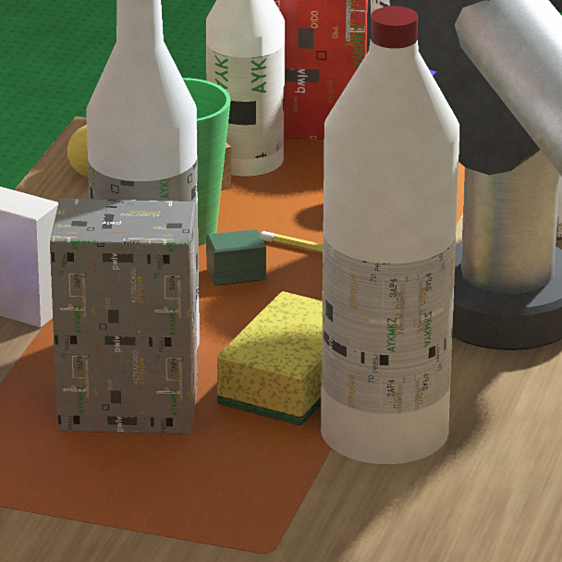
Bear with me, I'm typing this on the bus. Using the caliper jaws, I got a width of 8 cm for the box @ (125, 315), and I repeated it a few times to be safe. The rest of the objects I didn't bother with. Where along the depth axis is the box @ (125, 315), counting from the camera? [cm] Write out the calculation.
Real size = 8.0 cm, as given
Edge pixels: (53, 317), (196, 315)
Size in the image = sqrt((196 - 53)^2 + (317 - 315)^2) = 143 px
Focal length: about 3030 px
Distance = focal length * real size / size in the image = 3030 * 8.0 / 143 = 169.5 cm
